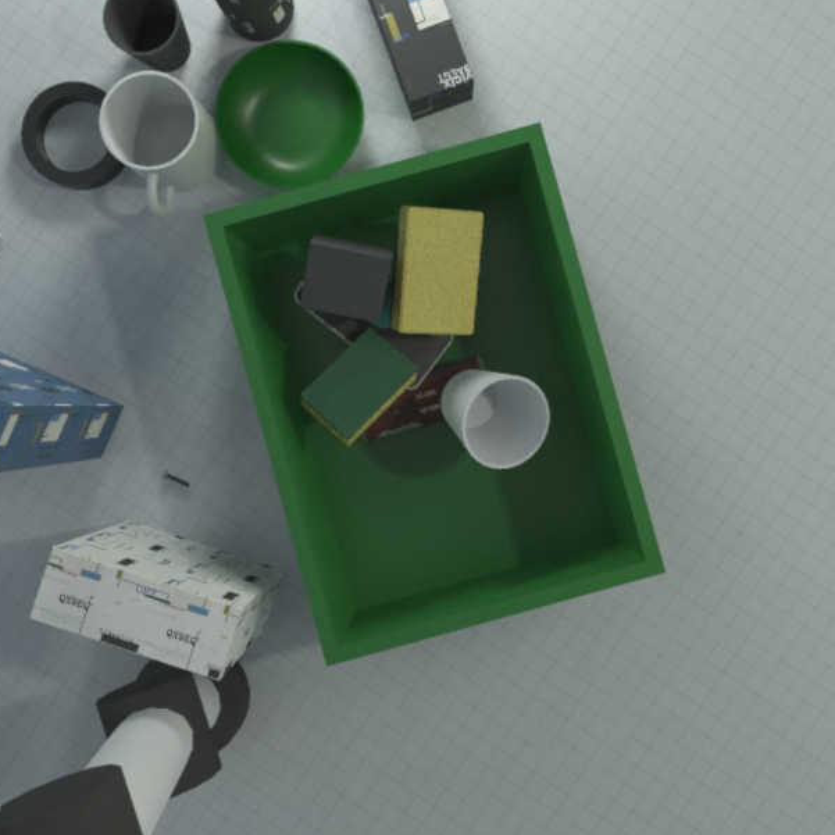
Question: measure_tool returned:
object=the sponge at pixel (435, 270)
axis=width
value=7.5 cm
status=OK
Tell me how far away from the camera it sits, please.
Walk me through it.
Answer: Real size ≈ 7.5 cm (your figure)
Endpoints: (393, 268), (476, 274)
Size in the image = sqrt((476 - 393)^2 + (274 - 268)^2) = 83 px
Focal length ≈ 1090 px
Distance from the camera = focal length * real size / size in the image = 1090 * 7.5 / 83 = 98.5 cm
